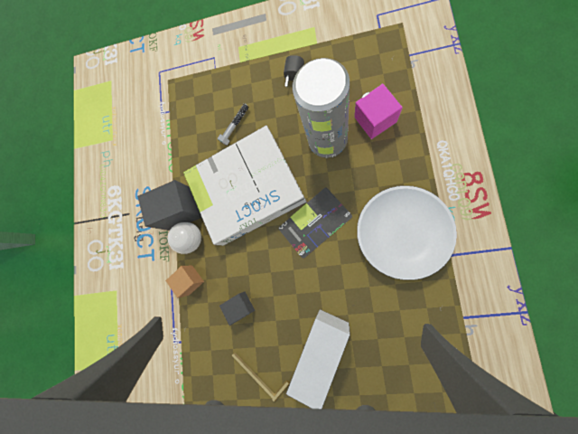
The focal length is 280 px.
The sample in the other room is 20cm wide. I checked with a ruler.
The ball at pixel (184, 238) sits 37cm from the camera.
